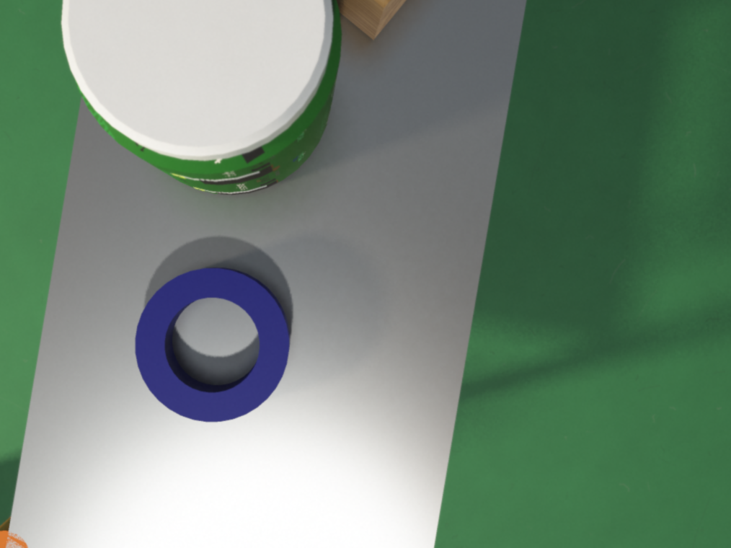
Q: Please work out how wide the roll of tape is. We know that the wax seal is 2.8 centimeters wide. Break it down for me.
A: Distance: about 32.7 cm
Edge pixels: (135, 344), (289, 344)
Span in pixels = 289 - 135 = 154 px
Focal length: about 970 px
Actual span = distance * span in pixels / focal length = 32.7 * 154 / 970 = 5.2 cm
